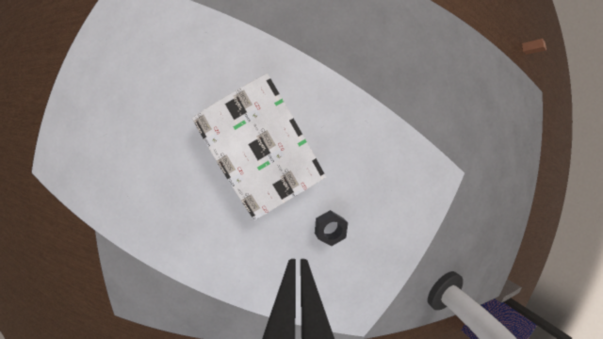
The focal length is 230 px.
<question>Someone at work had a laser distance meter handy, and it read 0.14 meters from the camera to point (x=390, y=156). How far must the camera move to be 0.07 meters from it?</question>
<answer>0.07 meters.</answer>
